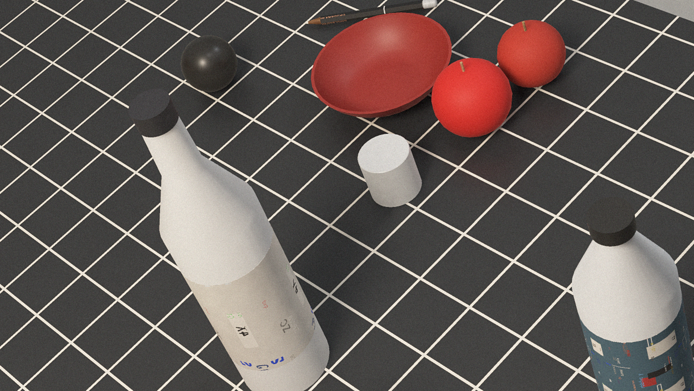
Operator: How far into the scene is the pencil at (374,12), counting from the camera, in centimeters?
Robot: ~141.6 cm
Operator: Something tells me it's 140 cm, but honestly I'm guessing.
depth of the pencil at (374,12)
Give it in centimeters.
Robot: ~141.6 cm
